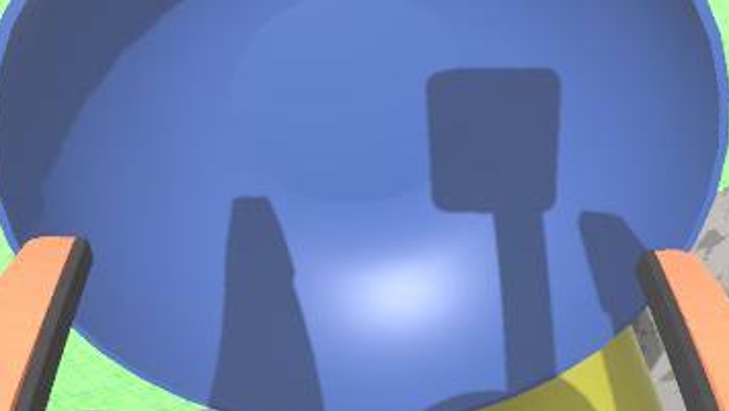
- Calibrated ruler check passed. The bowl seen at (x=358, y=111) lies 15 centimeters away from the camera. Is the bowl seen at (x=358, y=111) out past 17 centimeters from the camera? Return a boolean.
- false
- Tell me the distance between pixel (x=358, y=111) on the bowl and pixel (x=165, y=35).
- 5 centimeters
